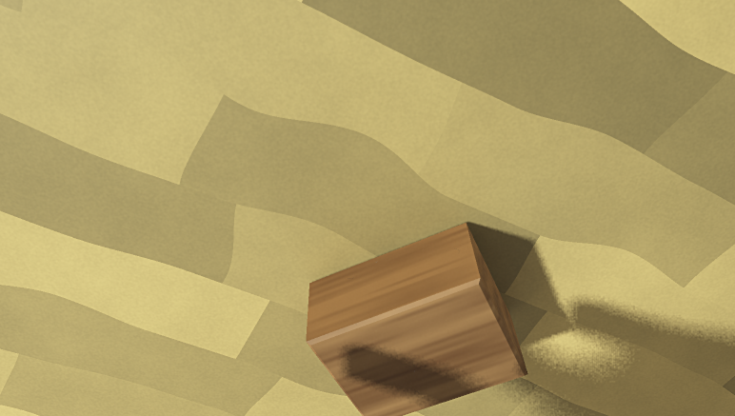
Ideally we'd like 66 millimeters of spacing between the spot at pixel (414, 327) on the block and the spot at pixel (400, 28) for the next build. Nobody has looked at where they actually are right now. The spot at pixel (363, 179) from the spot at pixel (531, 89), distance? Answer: Approx. 41 millimeters
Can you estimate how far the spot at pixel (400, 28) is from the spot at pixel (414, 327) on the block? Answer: Approx. 63 millimeters
